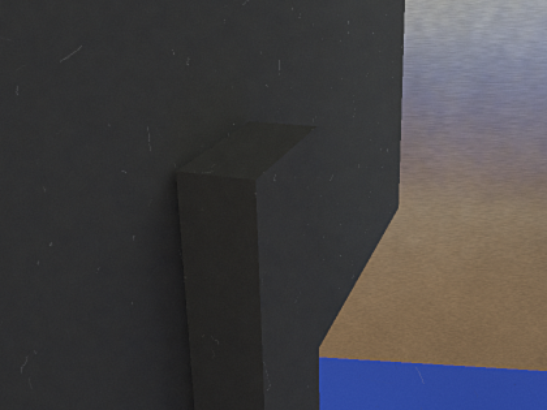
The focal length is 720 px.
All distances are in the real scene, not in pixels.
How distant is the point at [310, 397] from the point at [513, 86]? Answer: 66.3 cm
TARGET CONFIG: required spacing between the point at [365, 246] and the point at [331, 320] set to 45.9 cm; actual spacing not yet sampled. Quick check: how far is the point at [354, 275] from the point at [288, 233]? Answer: 21.6 cm
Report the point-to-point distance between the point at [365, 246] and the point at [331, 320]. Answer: 7.4 cm
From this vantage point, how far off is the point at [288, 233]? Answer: 22.9 cm
